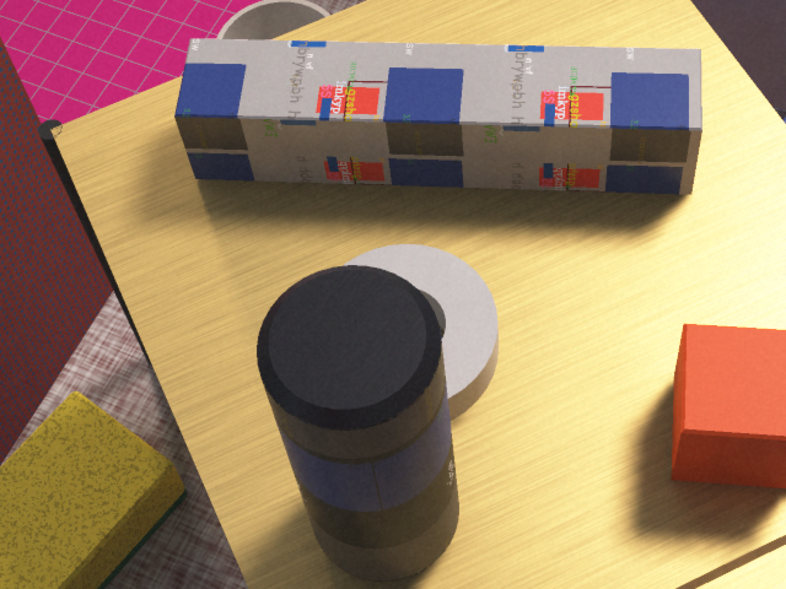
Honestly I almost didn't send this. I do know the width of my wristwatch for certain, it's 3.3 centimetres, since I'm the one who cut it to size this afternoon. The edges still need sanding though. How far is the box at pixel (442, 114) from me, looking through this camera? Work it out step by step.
True size ≈ 5.7 cm
Endpoints: (436, 185), (440, 43)
Apparent size = √((440 − 436)² + (185 − 43)²) = 142 px
Focal length ≈ 1500 px
Depth = focal length × true size / apparent size = 1500 × 5.7 / 142 = 60.2 cm
